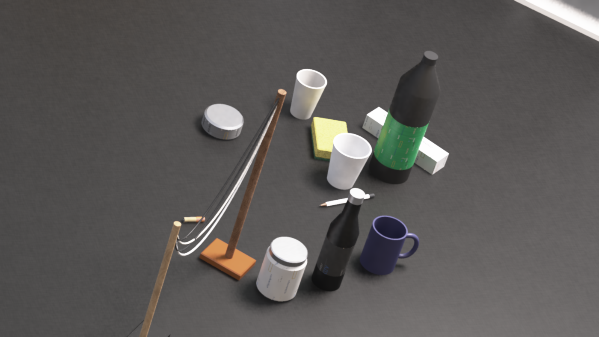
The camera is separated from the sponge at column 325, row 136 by 5.27 m.
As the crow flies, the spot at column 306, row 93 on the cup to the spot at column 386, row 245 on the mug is 0.49 m.
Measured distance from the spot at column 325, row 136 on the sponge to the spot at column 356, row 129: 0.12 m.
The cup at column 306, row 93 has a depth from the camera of 5.18 m.
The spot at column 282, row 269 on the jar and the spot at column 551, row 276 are 0.64 m apart.
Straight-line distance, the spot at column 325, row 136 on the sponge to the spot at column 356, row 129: 0.12 m.
